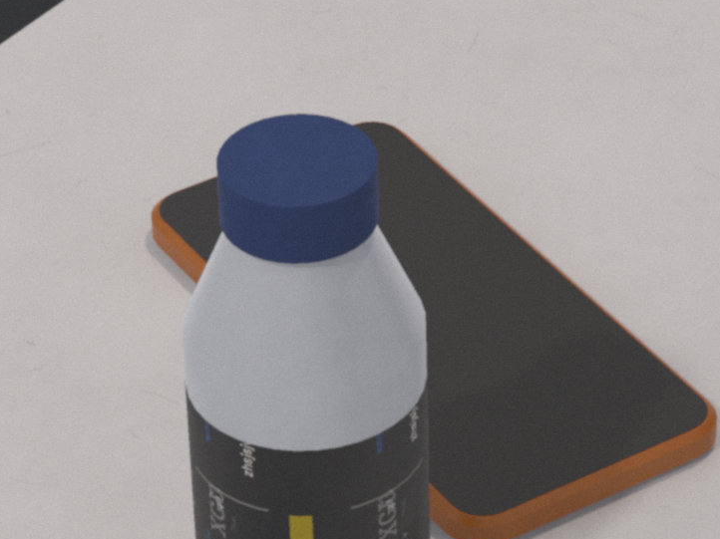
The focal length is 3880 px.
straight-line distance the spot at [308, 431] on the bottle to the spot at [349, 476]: 0.014 meters
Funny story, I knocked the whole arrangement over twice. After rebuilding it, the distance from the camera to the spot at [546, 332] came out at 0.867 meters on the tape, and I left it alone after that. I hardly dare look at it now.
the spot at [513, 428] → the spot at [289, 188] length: 0.144 meters
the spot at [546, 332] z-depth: 0.867 meters
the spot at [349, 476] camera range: 0.737 meters
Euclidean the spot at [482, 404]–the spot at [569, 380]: 0.021 meters
